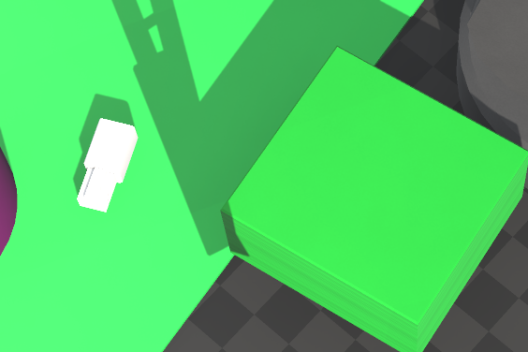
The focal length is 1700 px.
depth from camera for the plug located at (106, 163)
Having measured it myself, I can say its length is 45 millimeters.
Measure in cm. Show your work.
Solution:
Actual span ~ 4.5 cm (from the question)
Edge pixels: (90, 208), (120, 123)
Span in the image = sqrt((120 - 90)**2 + (208 - 123)**2) = 90 px
Depth = focal length * actual span / span in the image = 1700 * 4.5 / 90 = 85.0 cm
